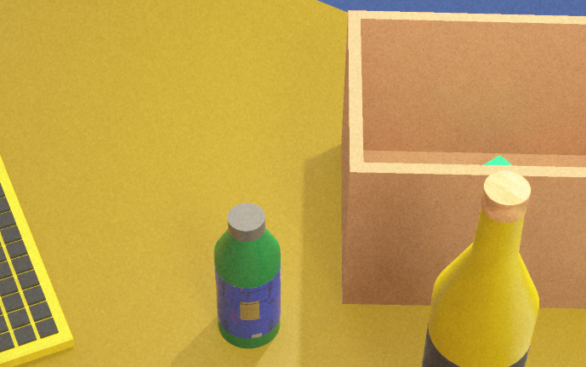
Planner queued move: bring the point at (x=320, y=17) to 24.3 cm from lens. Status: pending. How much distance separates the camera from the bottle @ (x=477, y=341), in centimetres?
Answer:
87.3
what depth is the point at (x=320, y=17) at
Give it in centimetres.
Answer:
139.7
